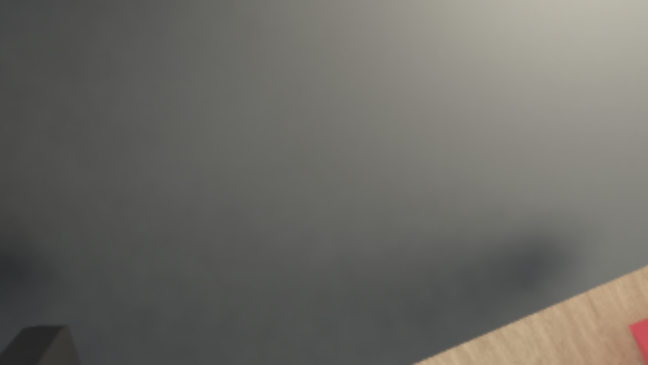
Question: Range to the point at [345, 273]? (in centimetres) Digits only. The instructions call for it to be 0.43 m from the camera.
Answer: 12.2

